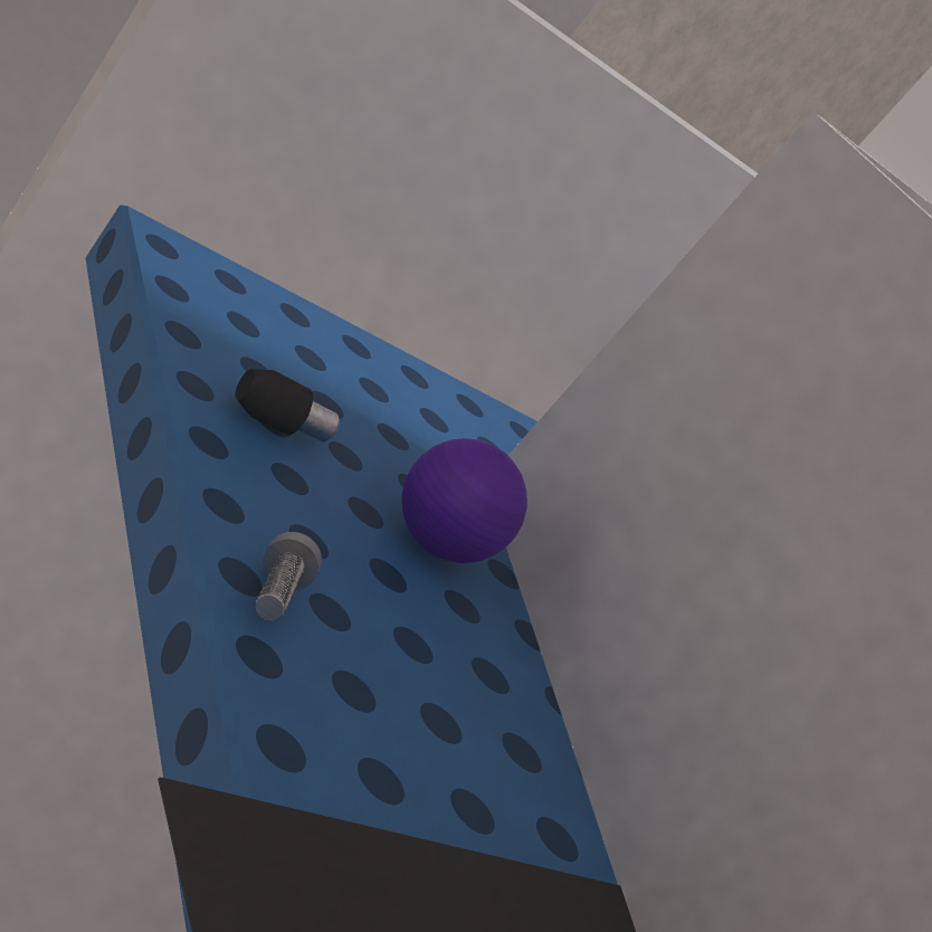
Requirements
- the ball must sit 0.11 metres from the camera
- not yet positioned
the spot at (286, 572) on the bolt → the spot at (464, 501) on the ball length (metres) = 0.085
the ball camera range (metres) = 0.43
